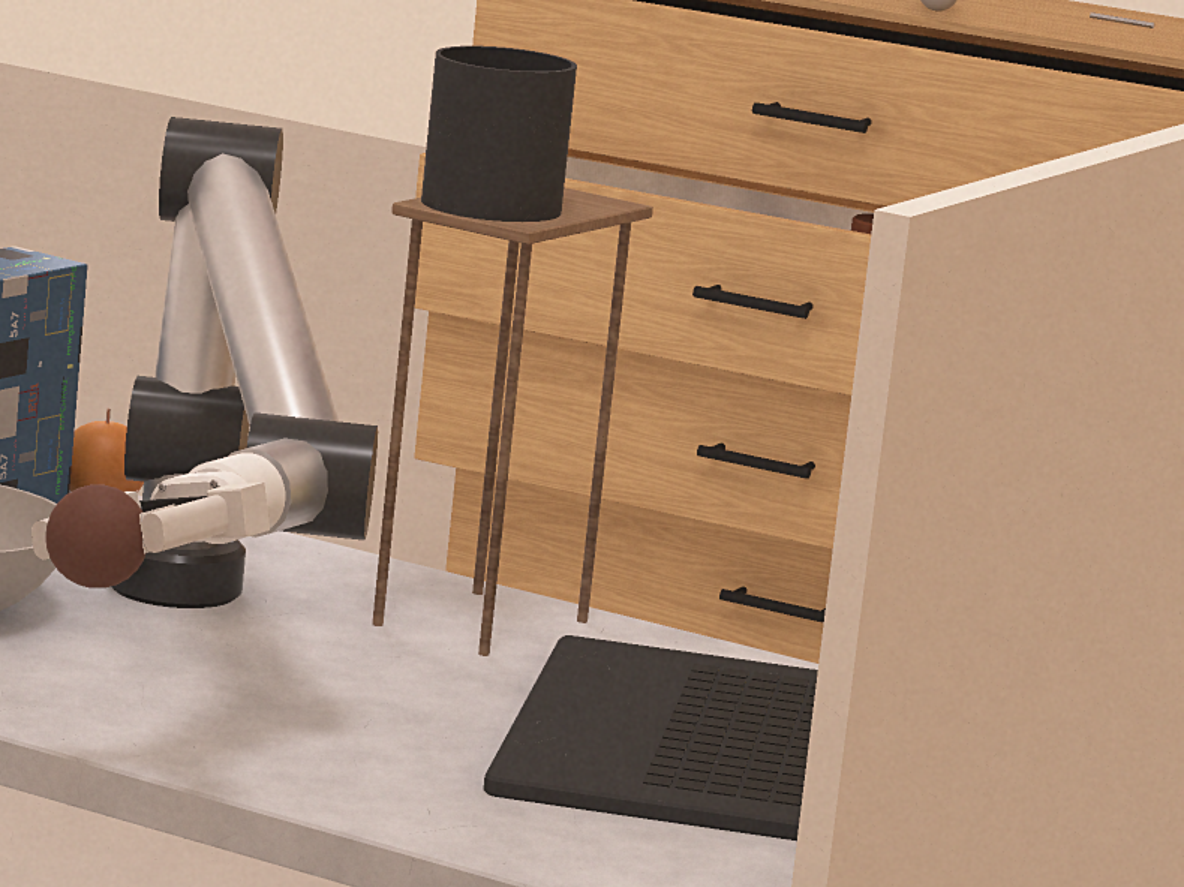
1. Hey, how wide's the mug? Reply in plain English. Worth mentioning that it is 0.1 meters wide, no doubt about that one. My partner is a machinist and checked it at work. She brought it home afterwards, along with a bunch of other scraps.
Width-wise, the mug comes in at 0.1 meters.
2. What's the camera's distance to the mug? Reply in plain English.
Relative to the camera, the mug sits at a depth of 3.53 meters.
